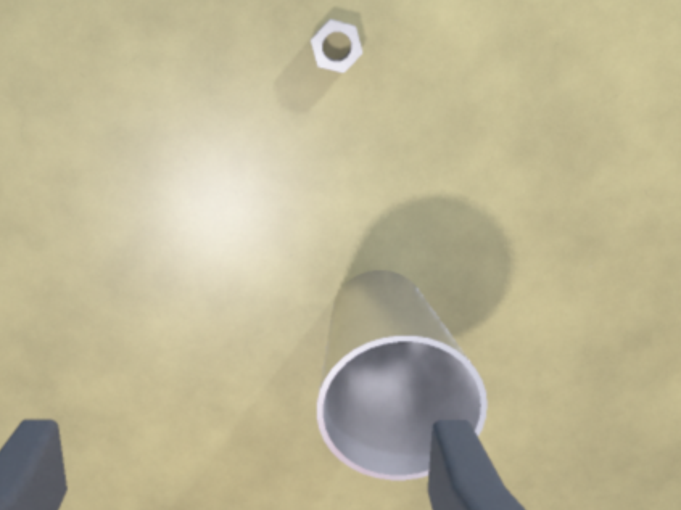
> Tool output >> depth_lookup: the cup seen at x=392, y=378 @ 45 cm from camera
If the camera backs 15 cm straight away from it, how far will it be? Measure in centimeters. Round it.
60 cm
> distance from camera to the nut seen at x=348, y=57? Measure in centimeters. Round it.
About 39 cm
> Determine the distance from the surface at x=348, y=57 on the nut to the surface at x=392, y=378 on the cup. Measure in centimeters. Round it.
About 20 cm
